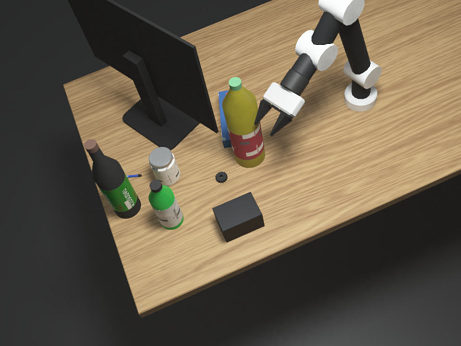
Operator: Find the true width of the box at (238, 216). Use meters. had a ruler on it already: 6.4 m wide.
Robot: I think there's been a mix-up: it looks like 0.11 m, not 6.4 m.
